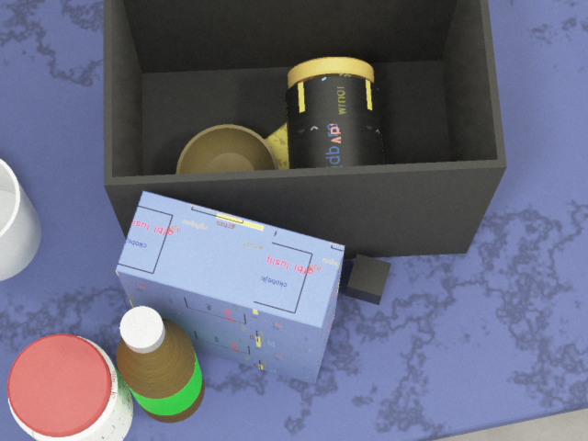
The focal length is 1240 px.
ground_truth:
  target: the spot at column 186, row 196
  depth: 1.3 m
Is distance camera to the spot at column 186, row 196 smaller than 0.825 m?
no
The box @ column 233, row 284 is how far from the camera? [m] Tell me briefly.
1.236 m from the camera.
